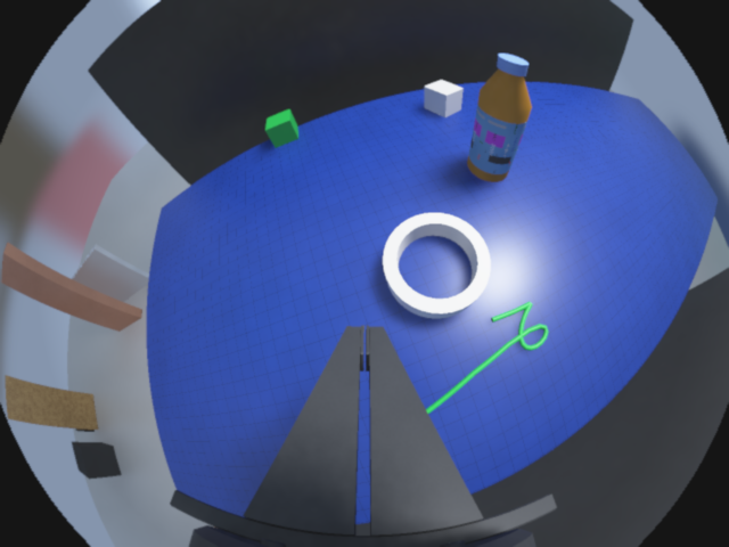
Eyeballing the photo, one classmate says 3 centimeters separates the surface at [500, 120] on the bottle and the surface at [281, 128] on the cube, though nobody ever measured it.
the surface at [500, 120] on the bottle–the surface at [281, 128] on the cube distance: 32 centimeters.
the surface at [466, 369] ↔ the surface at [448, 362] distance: 2 centimeters.
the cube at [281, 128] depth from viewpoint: 32 centimeters.
